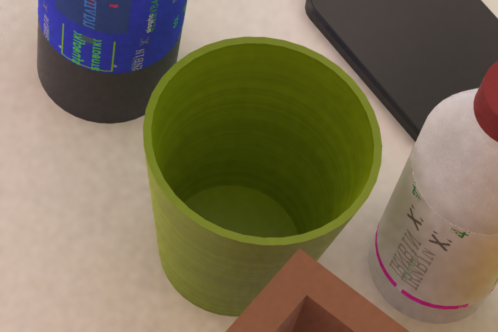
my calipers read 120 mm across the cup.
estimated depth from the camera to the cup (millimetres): 808
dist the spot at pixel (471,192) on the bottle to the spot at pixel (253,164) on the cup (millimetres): 152
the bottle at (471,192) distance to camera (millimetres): 697
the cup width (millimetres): 120
